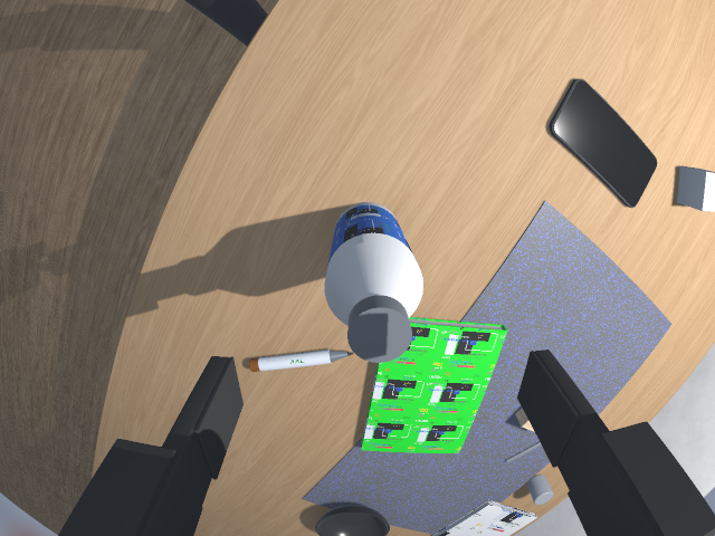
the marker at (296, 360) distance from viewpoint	36.5 cm
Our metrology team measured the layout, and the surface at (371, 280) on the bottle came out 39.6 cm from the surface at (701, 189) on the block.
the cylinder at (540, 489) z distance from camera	44.2 cm
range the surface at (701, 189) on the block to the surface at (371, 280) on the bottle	39.6 cm
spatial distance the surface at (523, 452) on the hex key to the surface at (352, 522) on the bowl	28.8 cm
